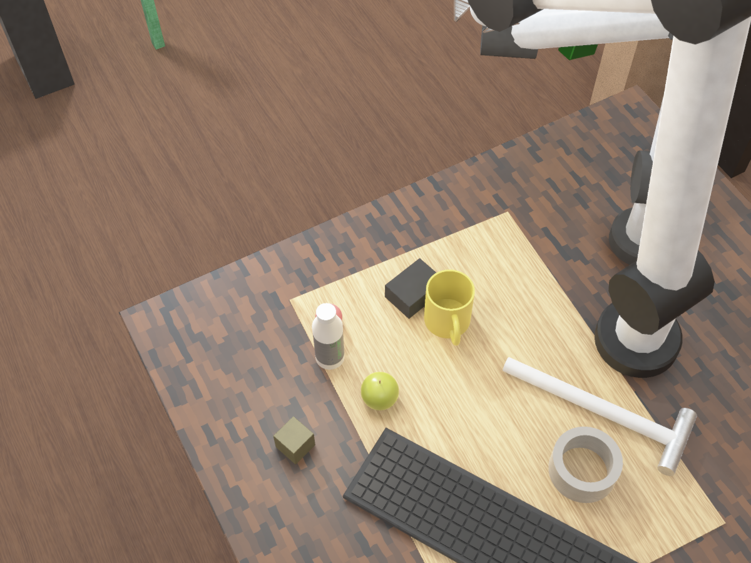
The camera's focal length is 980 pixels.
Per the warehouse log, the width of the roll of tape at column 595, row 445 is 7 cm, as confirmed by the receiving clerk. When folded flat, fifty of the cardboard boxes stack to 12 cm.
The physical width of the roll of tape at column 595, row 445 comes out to 7 cm.
